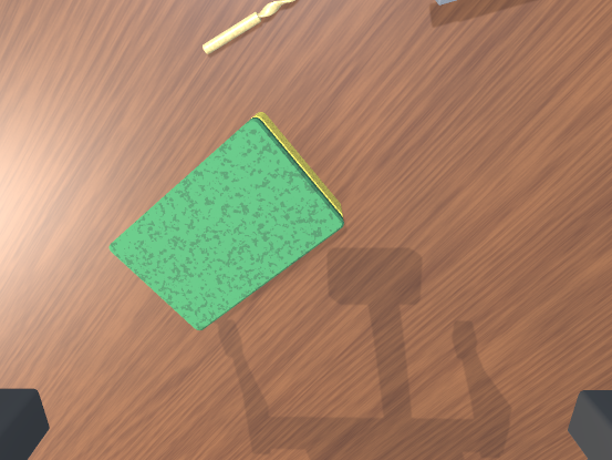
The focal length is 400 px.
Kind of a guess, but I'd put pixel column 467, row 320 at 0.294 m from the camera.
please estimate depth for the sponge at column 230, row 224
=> 0.169 m
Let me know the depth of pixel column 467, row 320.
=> 0.213 m
